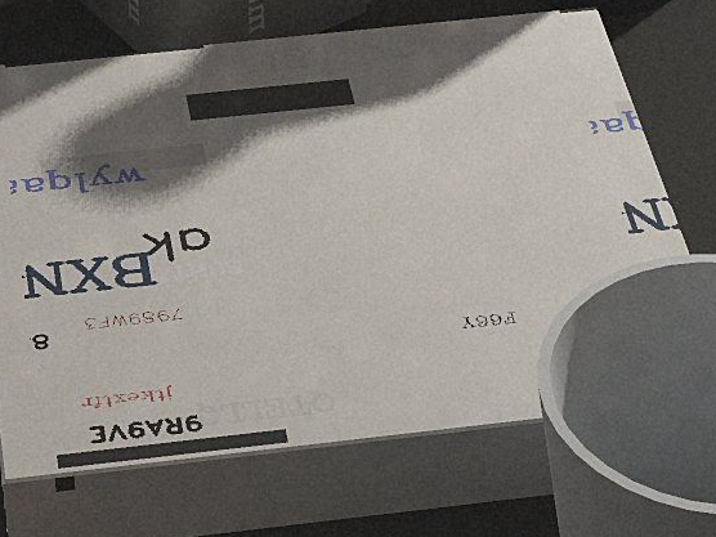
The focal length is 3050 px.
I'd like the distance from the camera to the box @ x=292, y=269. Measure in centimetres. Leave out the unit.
83.6
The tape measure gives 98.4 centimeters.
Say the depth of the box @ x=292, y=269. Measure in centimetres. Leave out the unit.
98.4
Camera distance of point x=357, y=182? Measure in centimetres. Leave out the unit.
101.7
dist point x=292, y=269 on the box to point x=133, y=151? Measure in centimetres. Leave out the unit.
8.1
